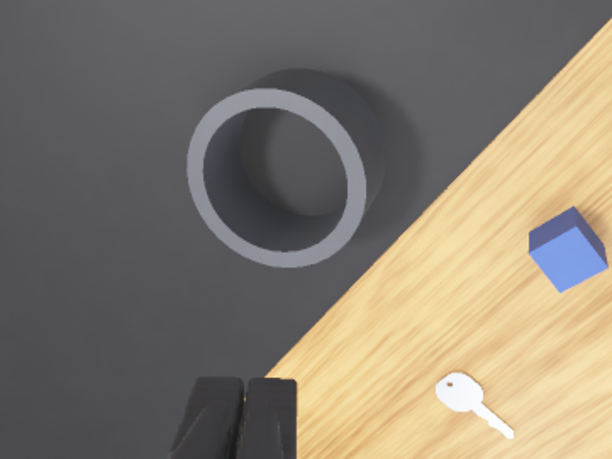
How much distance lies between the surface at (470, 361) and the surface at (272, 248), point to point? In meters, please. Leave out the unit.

0.14

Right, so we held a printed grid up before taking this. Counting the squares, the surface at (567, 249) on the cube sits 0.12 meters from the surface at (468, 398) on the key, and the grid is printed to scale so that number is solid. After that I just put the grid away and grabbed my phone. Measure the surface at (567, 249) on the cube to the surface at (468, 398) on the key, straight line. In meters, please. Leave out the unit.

0.12

